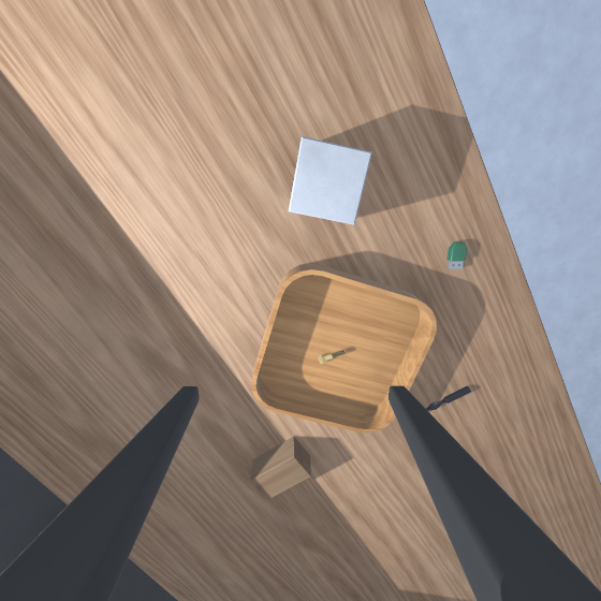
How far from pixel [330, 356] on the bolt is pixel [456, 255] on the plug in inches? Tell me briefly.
Roughly 6.8 inches in a straight line.
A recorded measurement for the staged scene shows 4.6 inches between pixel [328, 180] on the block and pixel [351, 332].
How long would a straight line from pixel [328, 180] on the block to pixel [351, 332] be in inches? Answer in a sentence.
It's 4.6 inches, as stated.
